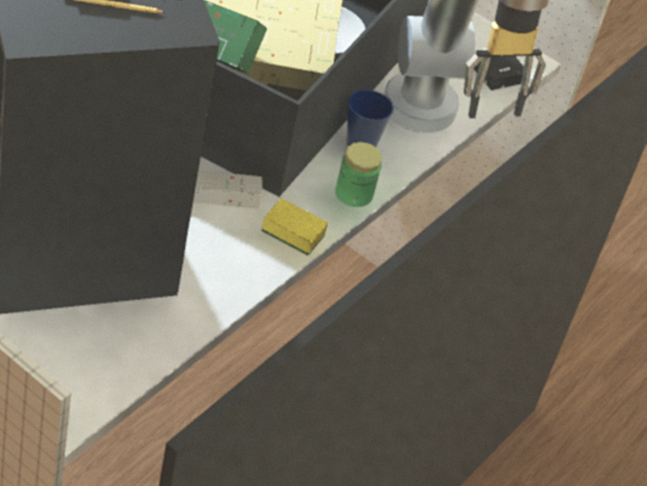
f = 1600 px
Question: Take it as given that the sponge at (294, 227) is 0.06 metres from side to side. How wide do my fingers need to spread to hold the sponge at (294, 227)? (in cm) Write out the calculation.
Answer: Physical size ≈ 6.0 cm (from the question)
There's nothing to calculate: the width is 6.0 cm.
